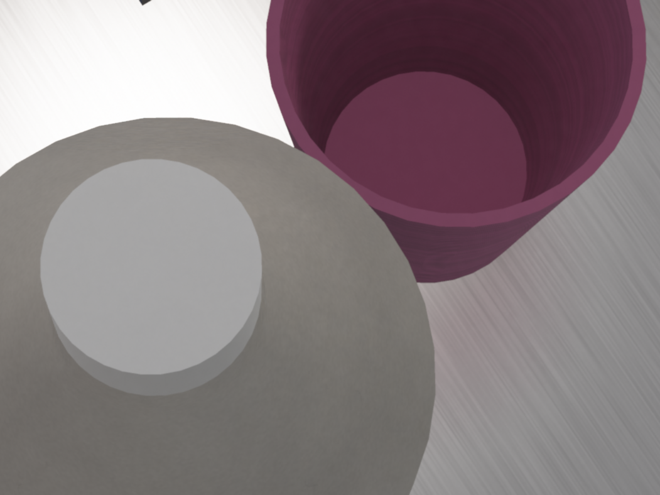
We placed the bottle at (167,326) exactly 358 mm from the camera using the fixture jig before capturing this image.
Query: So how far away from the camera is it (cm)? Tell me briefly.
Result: It's 35.8 cm, as stated.
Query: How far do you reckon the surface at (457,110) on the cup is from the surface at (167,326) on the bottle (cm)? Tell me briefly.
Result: I get 33.6 cm.
